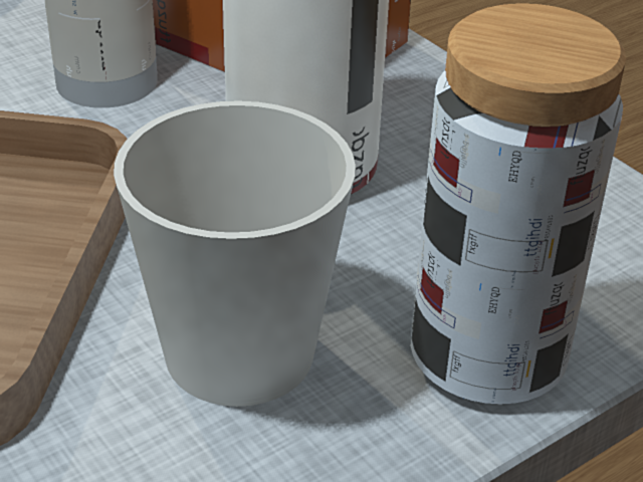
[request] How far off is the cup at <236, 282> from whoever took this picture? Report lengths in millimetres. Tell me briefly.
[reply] Looks like 381 mm.
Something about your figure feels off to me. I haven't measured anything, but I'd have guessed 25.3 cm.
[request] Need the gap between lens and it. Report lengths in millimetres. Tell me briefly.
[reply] Maybe 381 mm.
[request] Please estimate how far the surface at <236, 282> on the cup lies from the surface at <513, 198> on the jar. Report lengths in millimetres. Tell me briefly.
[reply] About 93 mm apart.
